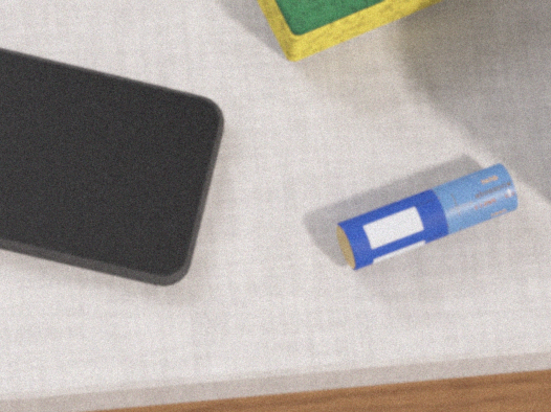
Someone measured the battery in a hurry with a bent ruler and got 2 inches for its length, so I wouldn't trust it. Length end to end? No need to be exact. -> 3 inches
